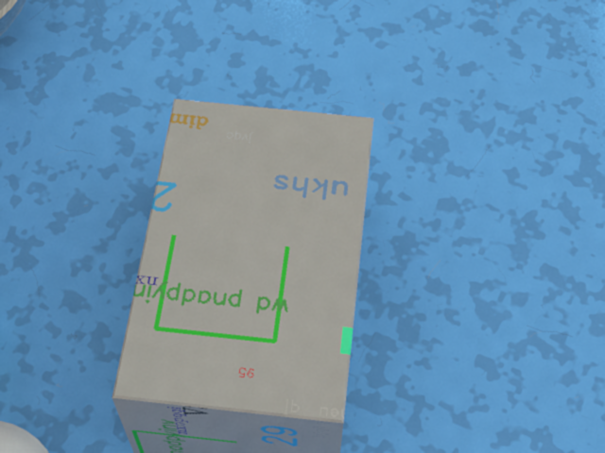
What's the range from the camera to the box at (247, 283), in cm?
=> 41 cm.
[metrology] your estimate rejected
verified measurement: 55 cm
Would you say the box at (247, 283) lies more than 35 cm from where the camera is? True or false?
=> True.
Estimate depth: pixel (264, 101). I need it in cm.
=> 71 cm.
